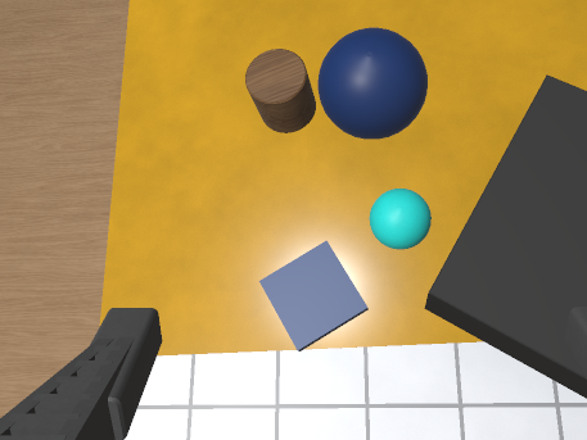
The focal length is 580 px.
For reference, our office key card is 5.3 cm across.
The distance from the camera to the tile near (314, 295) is 38 cm.
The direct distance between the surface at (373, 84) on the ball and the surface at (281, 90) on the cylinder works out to 7 cm.
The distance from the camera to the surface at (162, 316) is 41 cm.
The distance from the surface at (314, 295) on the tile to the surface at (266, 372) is 6 cm.
